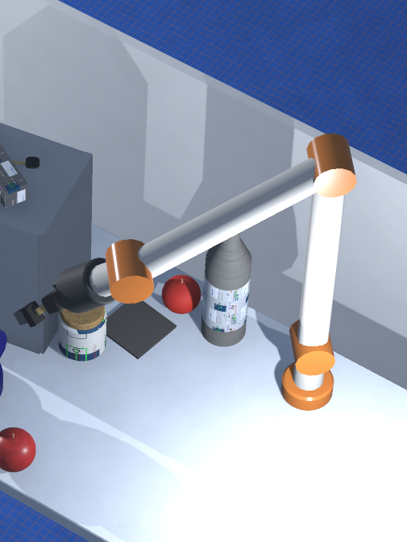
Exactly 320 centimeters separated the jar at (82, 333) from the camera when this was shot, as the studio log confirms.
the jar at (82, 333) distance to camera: 320 centimeters
